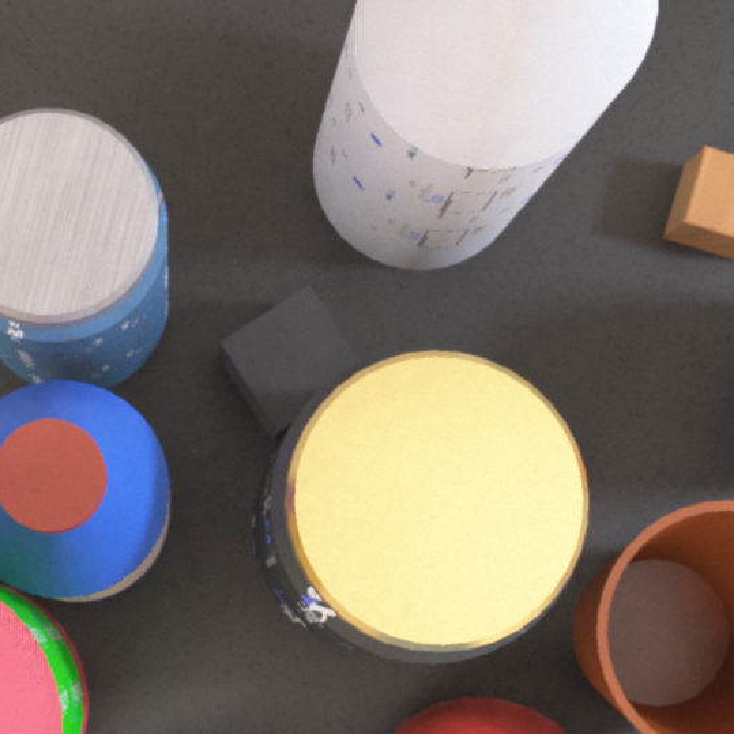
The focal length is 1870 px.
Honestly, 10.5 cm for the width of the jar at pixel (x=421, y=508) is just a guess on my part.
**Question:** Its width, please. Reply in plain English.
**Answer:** roughly 9 cm

